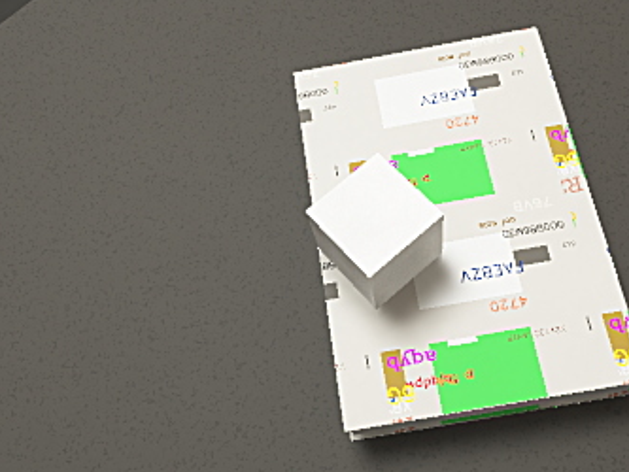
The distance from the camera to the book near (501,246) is 302 mm.
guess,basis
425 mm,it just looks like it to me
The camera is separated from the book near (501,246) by 302 mm.
